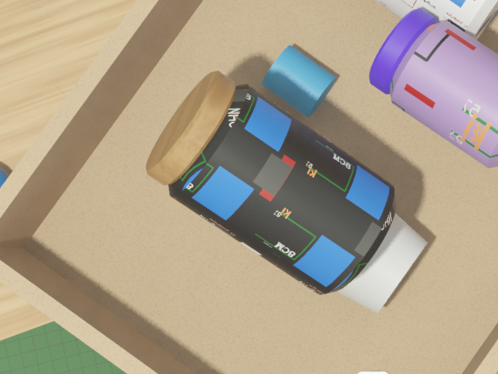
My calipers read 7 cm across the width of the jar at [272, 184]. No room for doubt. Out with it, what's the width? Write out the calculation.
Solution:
Real size = 7.0 cm, as given
No estimate is needed, so the answer is 7.0 cm.
